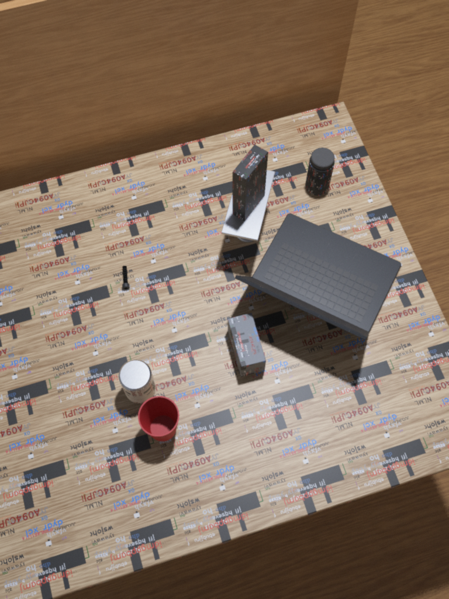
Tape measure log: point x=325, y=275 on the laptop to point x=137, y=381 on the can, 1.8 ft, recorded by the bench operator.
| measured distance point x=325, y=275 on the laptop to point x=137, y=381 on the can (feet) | 1.8 |
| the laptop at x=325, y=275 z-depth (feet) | 6 |
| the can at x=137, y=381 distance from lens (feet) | 5.3 |
